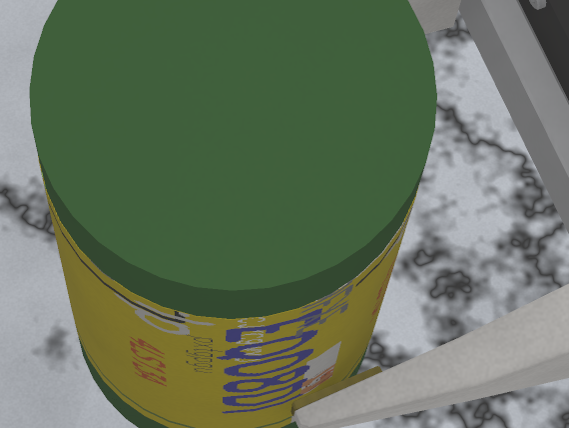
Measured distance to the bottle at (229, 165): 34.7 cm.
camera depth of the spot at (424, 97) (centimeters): 35.2
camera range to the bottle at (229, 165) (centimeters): 34.7
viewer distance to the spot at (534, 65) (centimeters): 45
